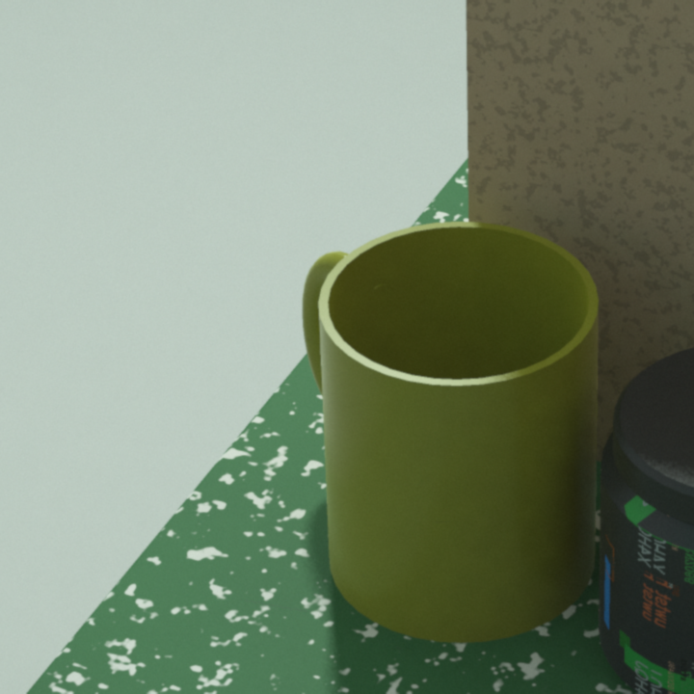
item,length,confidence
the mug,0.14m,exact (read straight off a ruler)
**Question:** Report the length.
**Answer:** Along its longest axis, the mug measures 0.14m.

